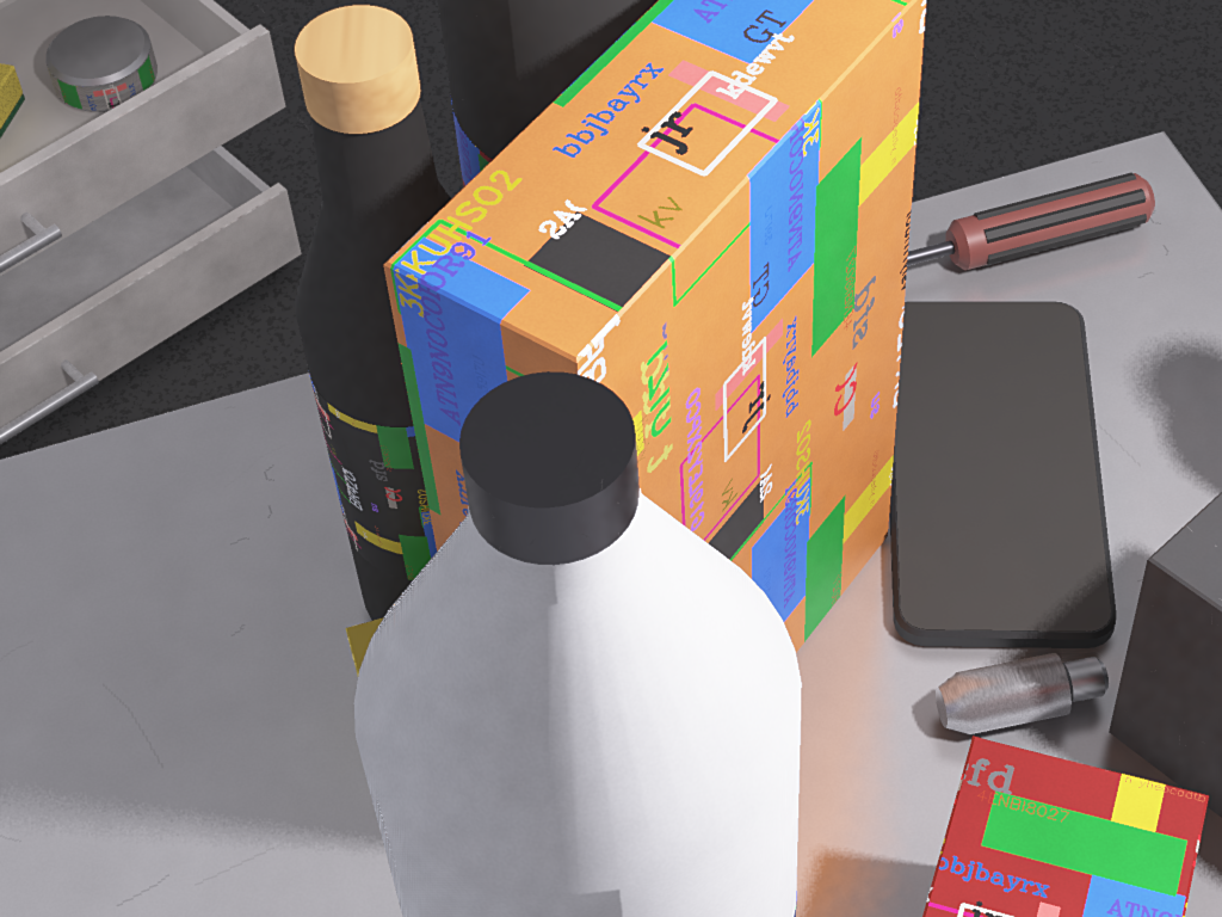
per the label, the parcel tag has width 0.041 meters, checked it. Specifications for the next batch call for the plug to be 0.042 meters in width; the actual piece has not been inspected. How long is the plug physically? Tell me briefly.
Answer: close to 0.054 meters
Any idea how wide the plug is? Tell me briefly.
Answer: The plug: about 0.019 meters.
